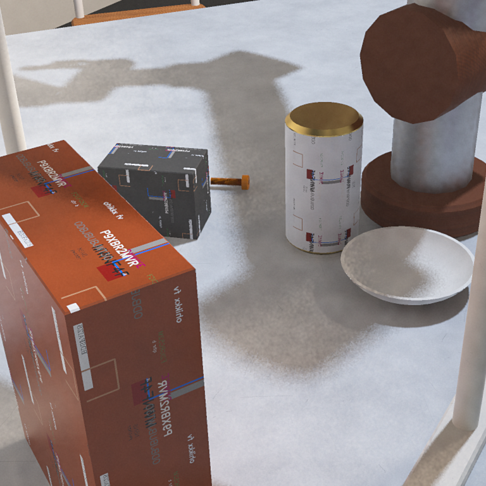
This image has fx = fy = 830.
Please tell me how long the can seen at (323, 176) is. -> About 133mm.
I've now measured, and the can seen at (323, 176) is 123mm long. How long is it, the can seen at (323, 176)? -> The answer is 123mm.
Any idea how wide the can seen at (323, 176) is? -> 59mm
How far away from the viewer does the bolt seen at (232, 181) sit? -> Depth: 787mm.
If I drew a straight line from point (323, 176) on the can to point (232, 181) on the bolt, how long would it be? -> It comes to 157mm.
